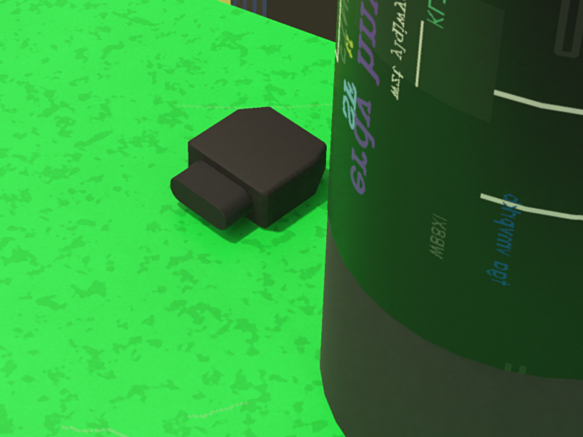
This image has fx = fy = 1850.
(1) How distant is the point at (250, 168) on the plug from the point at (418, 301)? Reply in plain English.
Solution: Estimated: 84 millimeters.
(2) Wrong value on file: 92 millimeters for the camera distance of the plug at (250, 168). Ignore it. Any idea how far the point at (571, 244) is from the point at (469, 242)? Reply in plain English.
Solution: Just about 15 millimeters.
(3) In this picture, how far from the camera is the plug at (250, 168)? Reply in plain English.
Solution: About 362 millimeters from the camera.
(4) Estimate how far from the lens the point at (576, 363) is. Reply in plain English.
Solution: Approximately 283 millimeters.
